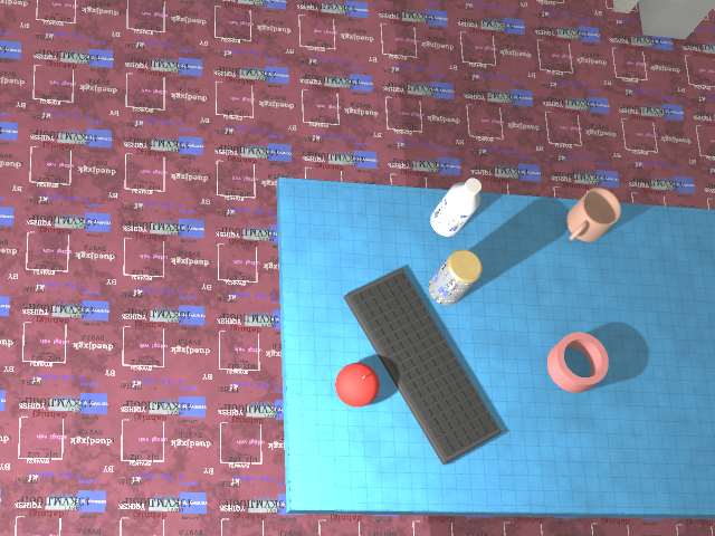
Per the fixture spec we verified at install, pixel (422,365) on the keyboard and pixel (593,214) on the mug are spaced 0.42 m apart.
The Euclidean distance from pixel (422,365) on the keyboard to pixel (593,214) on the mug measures 0.42 m.
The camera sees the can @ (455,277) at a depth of 2.16 m.
